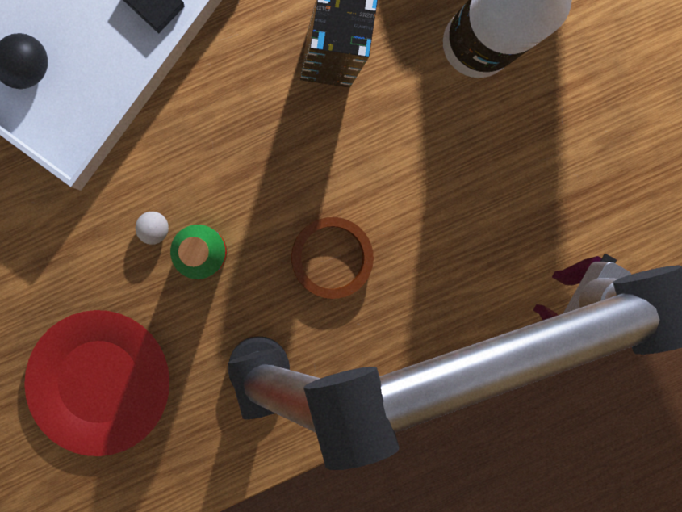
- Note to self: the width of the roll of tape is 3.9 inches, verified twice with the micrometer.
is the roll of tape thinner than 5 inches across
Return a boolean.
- true
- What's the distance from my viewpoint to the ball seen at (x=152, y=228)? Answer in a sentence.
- It's 49.8 inches away.
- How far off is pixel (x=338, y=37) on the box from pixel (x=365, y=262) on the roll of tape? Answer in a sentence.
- It comes to 12 inches.
